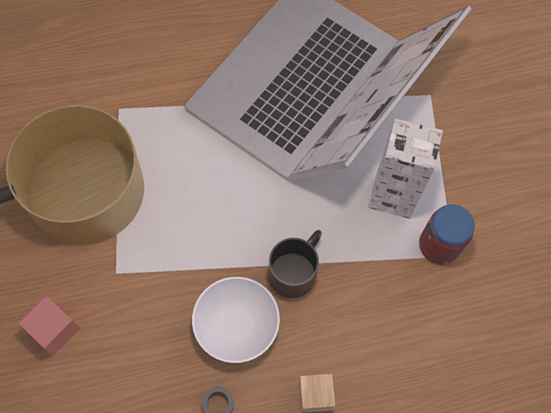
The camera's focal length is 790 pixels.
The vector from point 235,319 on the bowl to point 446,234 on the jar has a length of 35.5 cm.
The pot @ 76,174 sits 133.3 cm from the camera.
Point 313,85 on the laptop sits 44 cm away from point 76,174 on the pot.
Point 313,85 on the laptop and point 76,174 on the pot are 44 cm apart.
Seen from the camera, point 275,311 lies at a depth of 122.1 cm.
